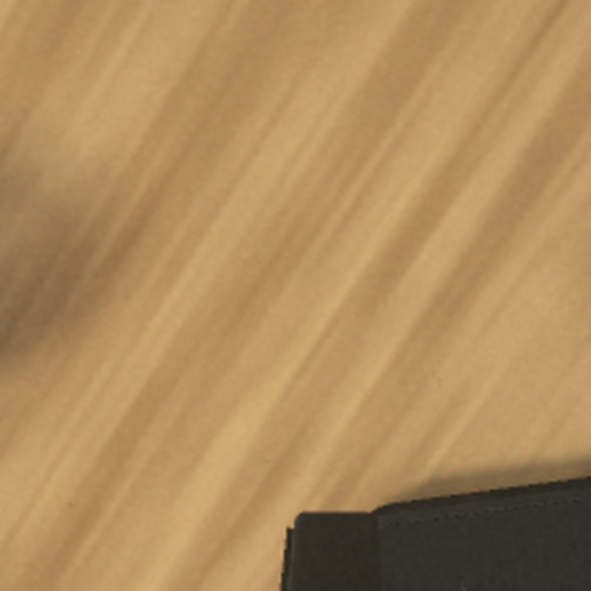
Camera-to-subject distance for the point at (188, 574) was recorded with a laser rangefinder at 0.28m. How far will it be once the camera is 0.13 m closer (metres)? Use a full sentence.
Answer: It works out to 0.15 m.
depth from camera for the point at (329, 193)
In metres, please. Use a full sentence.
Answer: The point at (329, 193) has a depth from the camera of 0.254 m.
